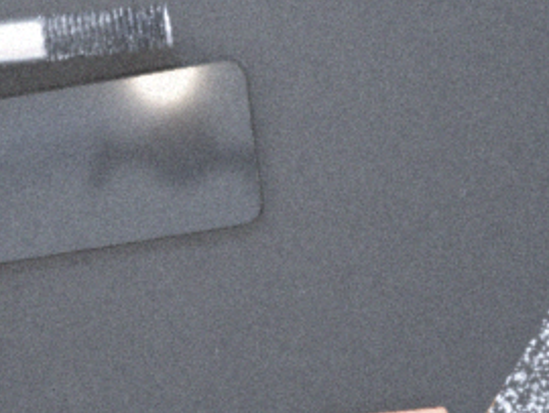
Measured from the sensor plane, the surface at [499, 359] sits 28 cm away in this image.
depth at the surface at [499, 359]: 28 cm
